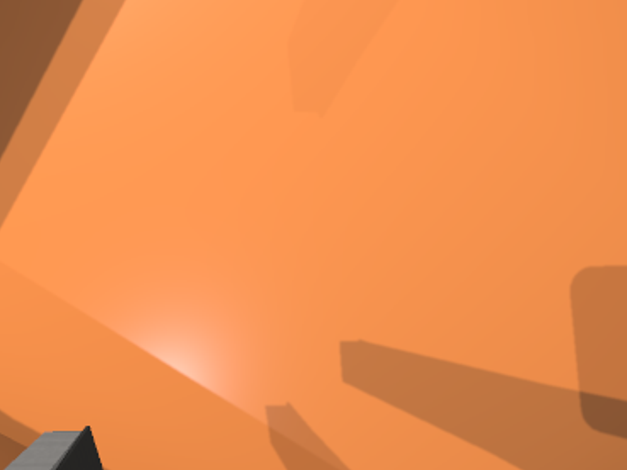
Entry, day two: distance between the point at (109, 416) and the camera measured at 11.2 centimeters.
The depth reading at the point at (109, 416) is 11.2 centimeters.
